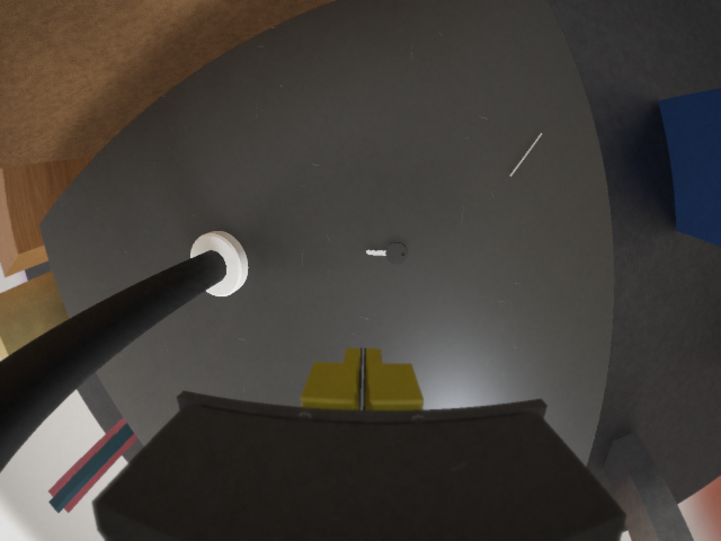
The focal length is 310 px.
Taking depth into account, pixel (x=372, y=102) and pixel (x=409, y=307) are 0.245 meters apart.
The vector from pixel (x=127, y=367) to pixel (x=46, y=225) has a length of 0.434 meters.
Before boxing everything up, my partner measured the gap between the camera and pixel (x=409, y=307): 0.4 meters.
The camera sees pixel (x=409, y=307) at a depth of 0.4 meters.
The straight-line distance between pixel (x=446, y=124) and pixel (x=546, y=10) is 0.233 meters.
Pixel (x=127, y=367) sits 0.585 meters from the camera.
